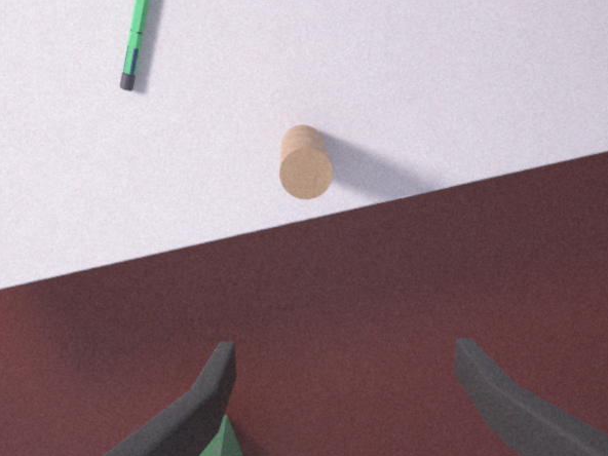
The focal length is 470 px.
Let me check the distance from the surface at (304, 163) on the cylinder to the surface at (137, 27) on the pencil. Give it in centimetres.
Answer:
They're about 16.8 cm apart.
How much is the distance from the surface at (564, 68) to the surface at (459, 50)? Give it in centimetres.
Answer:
approx 9.2 cm
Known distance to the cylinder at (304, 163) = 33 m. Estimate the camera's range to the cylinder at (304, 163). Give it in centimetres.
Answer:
About 32.6 cm, going by the photo. Is 33 m a typo?
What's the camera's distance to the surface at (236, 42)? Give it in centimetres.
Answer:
I'd estimate 37.7 cm.
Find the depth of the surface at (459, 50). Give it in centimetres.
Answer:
Somewhere near 38.3 cm.
